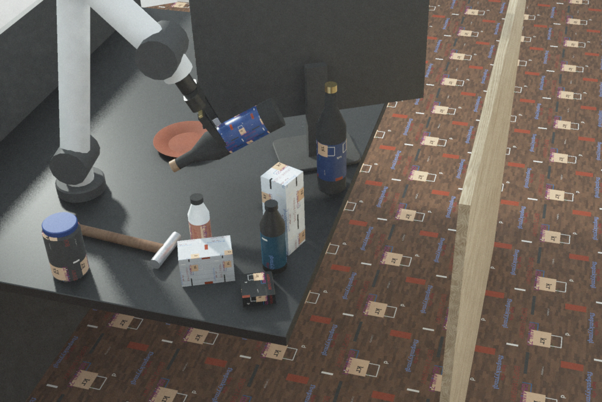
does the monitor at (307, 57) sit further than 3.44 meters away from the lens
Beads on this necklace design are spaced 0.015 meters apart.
No.
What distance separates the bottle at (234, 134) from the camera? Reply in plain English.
Estimated at 2.14 meters.
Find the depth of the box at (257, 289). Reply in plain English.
1.96 meters.
